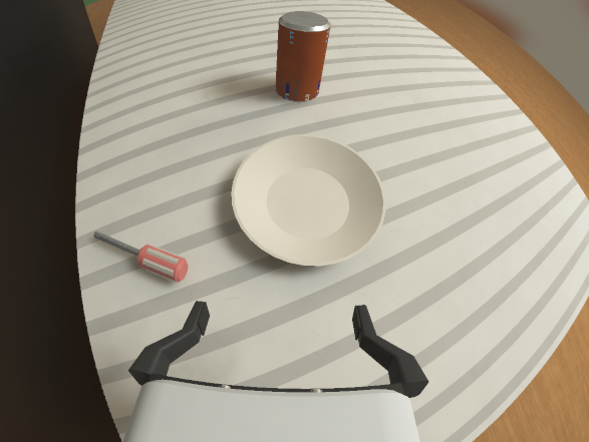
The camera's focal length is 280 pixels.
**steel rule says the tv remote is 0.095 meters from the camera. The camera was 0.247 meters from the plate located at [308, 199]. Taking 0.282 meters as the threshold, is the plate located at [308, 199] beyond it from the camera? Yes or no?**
No.

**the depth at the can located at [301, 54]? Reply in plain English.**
The range from the camera to the can located at [301, 54] is 0.252 meters.

